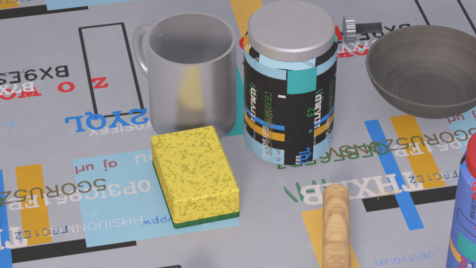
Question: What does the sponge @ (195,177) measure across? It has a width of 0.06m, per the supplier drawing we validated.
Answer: 0.06m

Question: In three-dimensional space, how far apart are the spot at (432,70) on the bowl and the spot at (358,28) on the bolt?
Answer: 0.08m

